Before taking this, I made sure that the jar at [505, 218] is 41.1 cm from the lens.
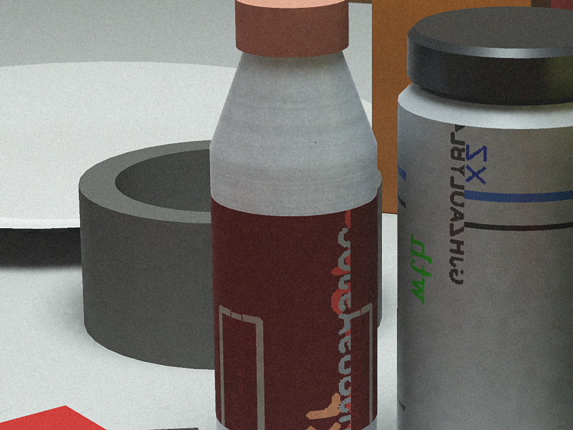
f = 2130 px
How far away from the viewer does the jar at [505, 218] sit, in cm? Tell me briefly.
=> The answer is 41.1 cm.
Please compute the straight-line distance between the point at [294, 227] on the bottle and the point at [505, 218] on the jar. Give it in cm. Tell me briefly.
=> Straight line: 4.1 cm.
